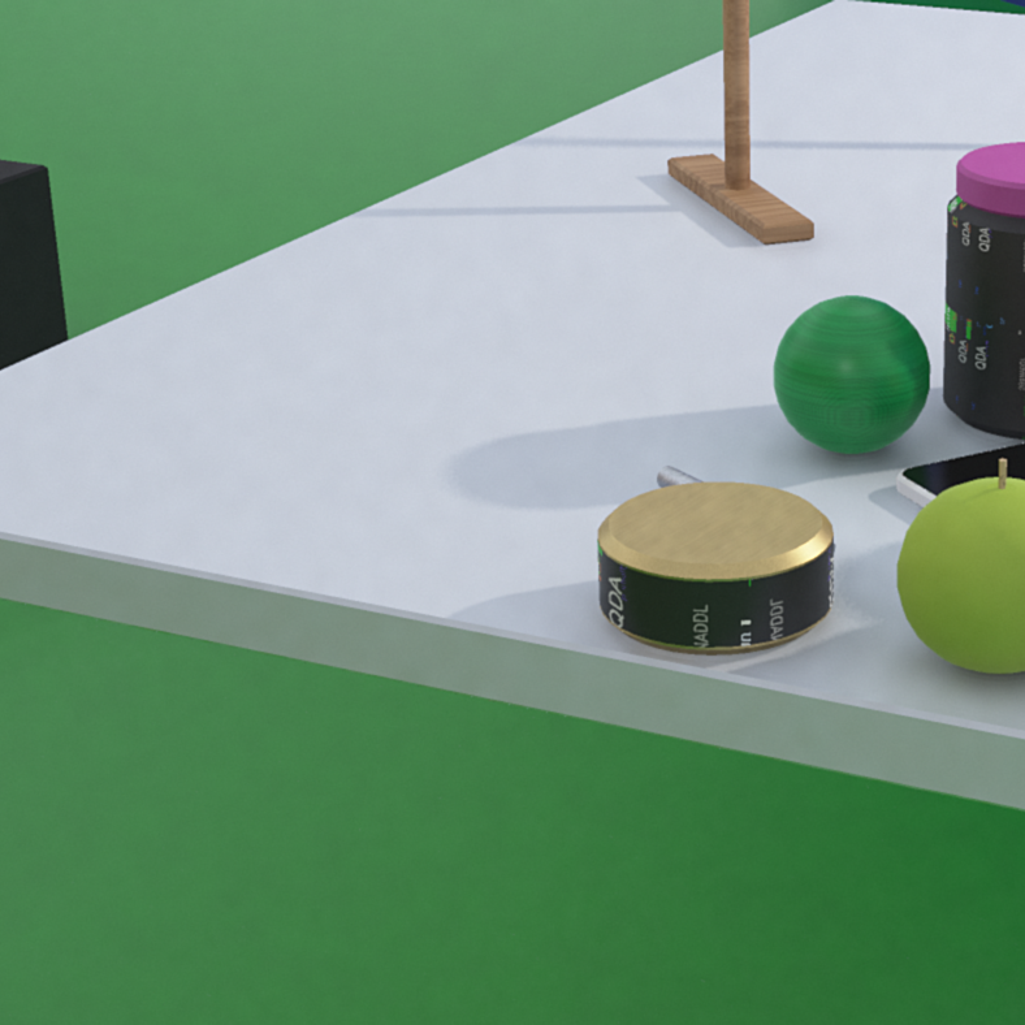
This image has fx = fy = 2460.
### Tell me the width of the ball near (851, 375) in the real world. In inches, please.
2.5 in

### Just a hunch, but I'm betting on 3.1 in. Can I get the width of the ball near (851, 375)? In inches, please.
2.5 in

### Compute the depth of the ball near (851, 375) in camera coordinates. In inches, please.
39.6 in

